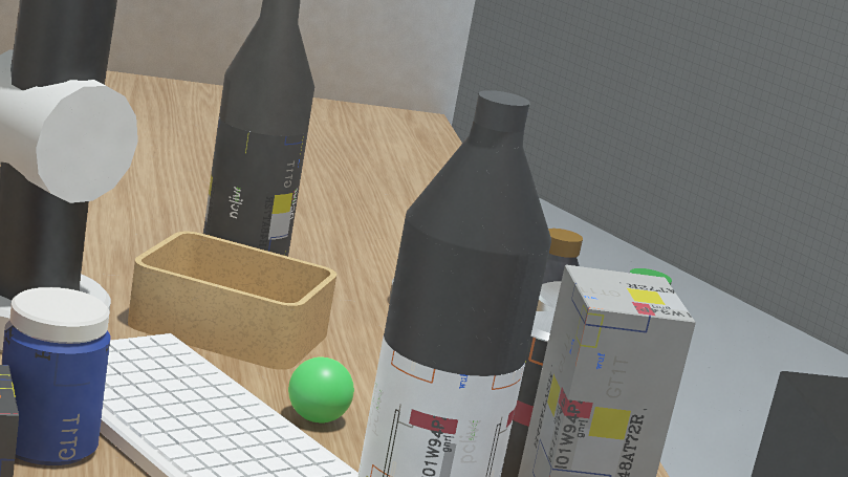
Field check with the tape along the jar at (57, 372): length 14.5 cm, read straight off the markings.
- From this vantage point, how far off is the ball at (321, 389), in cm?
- It's 159.2 cm away.
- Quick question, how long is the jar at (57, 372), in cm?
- The stated value is 14.5 cm.
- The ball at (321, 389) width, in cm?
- 5.8 cm wide.
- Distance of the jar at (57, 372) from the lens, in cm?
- 142.1 cm.
